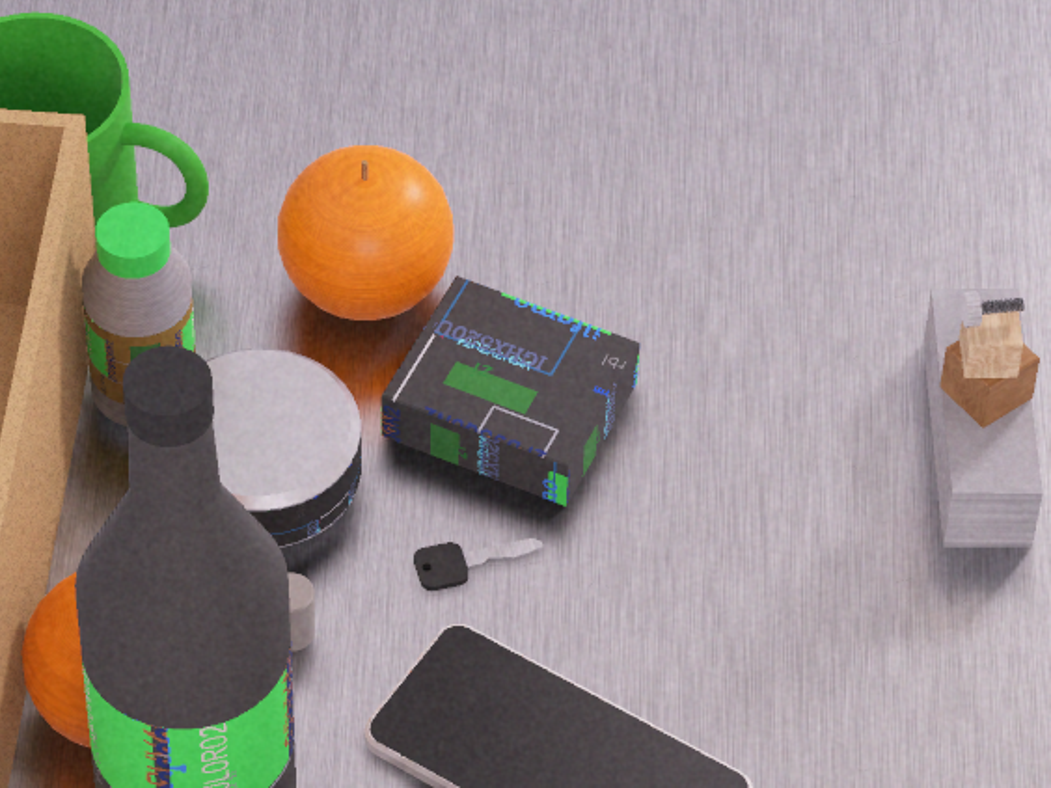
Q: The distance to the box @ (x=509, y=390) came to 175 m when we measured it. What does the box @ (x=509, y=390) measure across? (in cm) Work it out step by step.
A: 175 m can't be right, so I'll go by the picture.
Distance from the camera ≈ 174.8 cm
Edges: (411, 351), (609, 427)
Span in the image = √((609 − 411)² + (427 − 351)²) = 212 px
Focal length ≈ 4190 px
Actual span = distance from the camera × span in the image / focal length = 174.8 × 212 / 4190 = 8.8 cm
